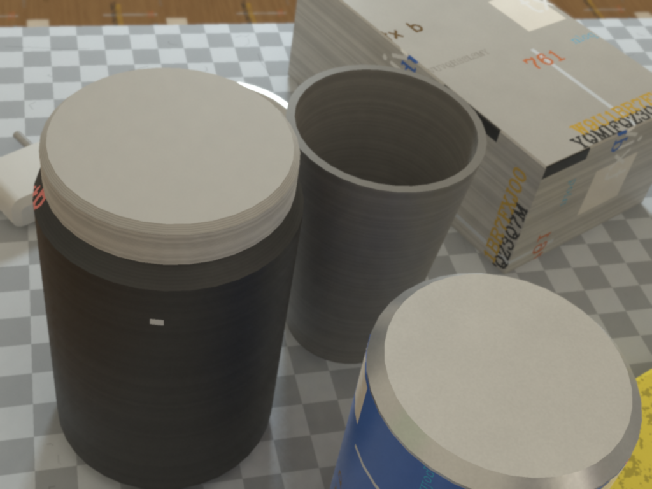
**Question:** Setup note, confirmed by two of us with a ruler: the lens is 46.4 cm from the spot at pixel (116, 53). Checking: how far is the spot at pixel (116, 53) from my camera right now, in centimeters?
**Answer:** 46.4 cm

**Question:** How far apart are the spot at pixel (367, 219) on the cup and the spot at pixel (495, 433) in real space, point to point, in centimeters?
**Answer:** about 9.2 cm

